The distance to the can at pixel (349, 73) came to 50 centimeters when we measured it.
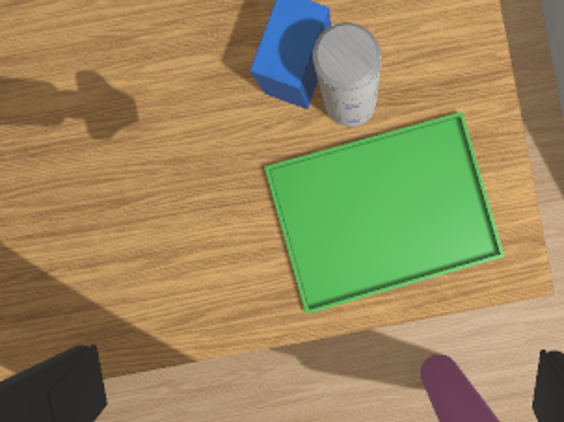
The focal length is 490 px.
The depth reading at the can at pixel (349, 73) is 50 centimeters.
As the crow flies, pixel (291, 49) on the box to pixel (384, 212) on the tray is 24 centimeters.
